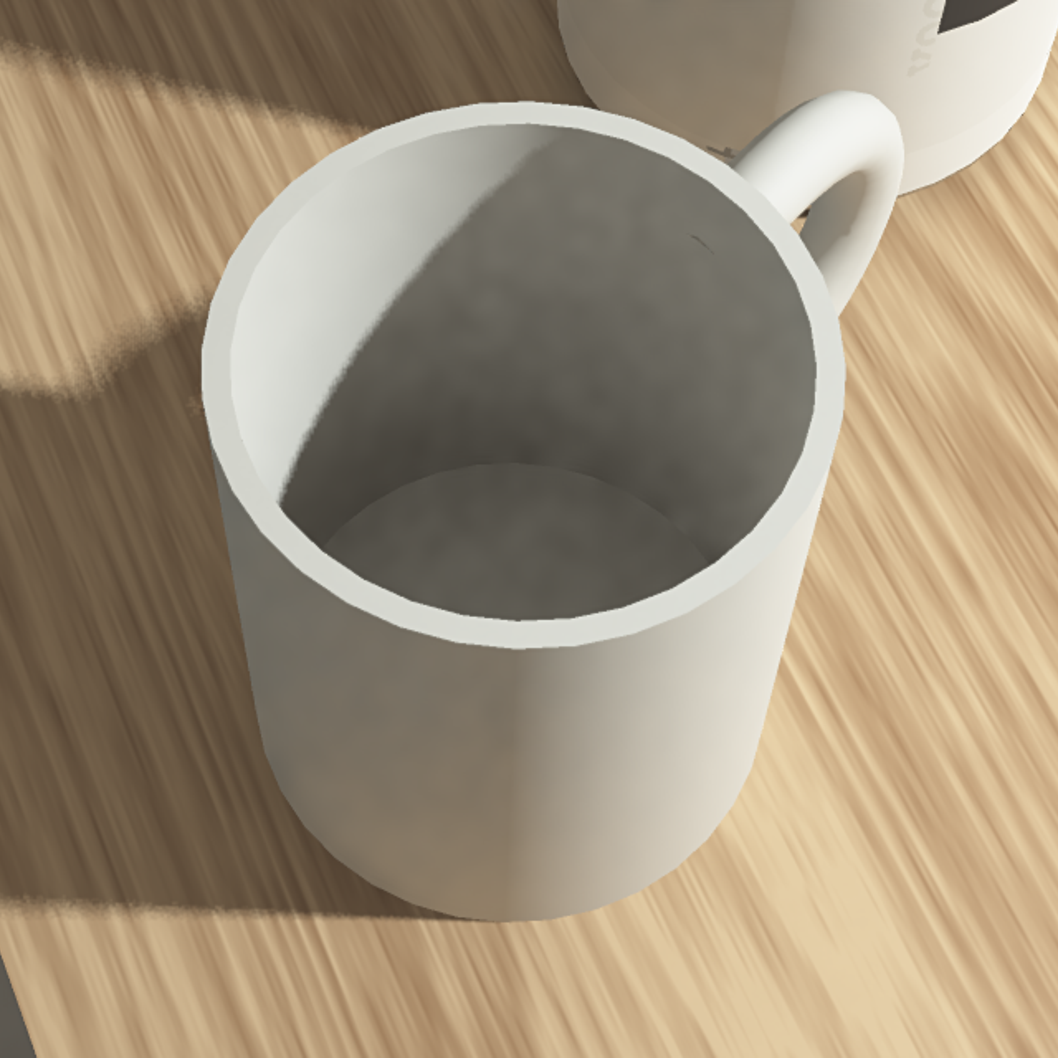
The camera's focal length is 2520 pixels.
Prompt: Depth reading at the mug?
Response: 34.2 cm

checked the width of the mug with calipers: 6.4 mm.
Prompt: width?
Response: About 6.4 cm, going by the photo. Is 6.4 mm a typo?

